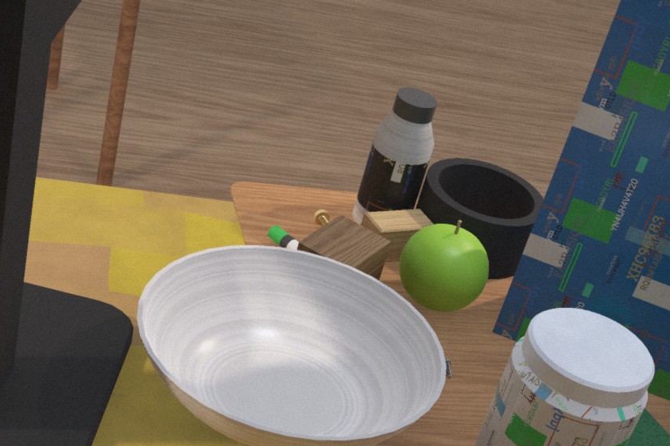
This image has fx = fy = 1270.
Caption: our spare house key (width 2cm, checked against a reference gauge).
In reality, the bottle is 4.2cm wide.
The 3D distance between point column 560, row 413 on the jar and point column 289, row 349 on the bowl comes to 20.9cm.
